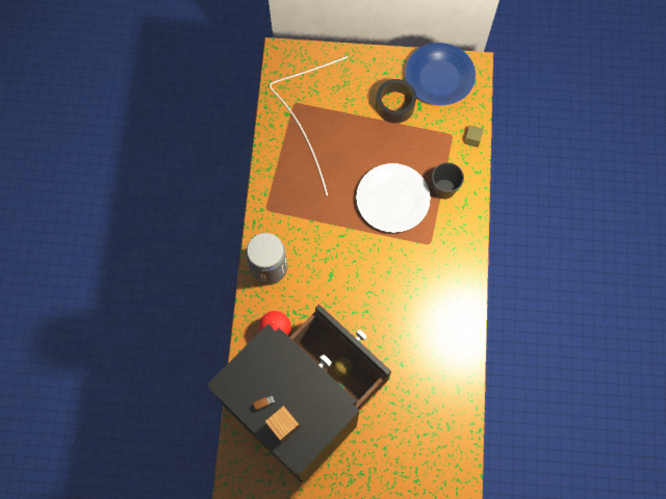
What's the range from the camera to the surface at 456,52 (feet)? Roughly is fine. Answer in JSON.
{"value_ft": 7}
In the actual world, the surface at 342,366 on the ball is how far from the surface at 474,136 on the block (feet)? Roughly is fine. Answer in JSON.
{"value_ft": 2}
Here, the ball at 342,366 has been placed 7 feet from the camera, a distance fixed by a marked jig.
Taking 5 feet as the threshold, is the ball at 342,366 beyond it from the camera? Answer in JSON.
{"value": true}
